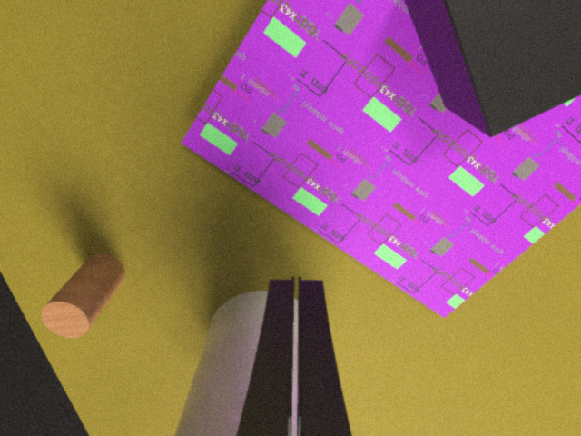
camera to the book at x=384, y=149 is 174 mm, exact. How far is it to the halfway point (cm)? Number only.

8.7

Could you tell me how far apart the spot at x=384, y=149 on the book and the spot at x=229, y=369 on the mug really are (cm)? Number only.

12

